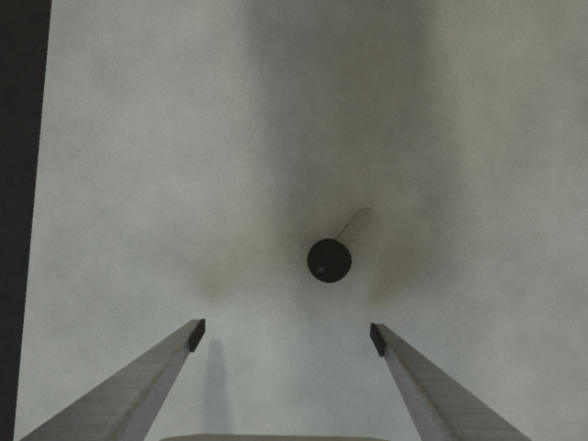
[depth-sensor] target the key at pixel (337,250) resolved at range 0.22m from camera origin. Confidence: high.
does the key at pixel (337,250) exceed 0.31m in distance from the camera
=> no
